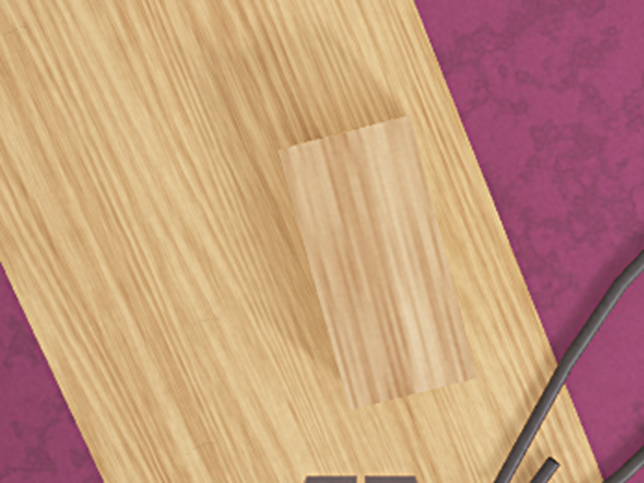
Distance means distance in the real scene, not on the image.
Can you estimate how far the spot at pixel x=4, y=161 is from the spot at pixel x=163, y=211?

~7 cm

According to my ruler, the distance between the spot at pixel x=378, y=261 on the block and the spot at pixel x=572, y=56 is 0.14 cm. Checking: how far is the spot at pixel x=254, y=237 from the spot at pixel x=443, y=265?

About 8.5 cm, straight-line.

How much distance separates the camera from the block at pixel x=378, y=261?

Maybe 37.4 cm.

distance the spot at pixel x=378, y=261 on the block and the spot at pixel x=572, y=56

I think there's been a mix-up: it looks like 11.9 cm, not 0.14 cm.

